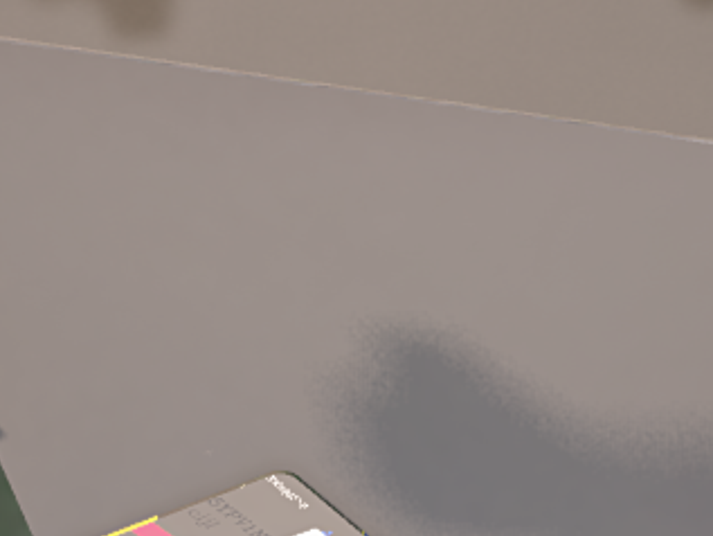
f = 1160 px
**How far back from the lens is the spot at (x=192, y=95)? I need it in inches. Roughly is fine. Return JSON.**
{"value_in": 6}

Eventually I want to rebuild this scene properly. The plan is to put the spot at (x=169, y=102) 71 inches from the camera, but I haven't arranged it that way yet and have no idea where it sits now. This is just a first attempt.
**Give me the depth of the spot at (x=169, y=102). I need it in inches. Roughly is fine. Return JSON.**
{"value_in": 6}

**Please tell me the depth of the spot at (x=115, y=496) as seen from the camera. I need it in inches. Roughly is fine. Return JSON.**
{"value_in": 8}

